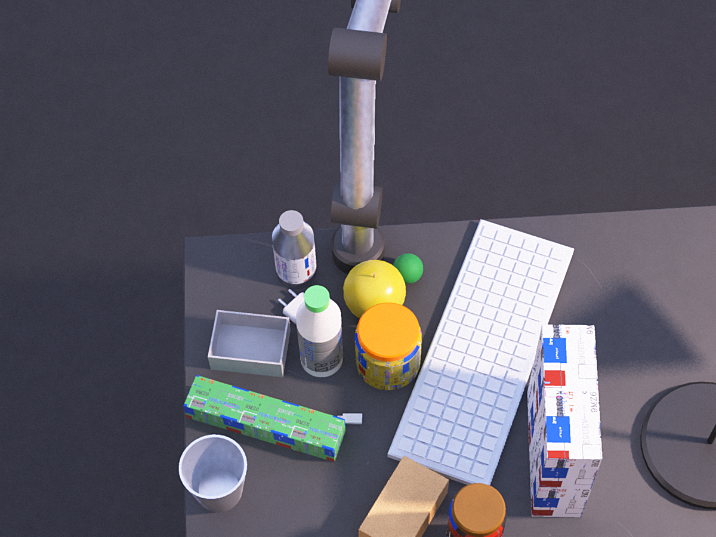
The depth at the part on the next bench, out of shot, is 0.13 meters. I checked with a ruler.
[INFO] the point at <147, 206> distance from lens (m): 2.87
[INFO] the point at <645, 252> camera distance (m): 1.96
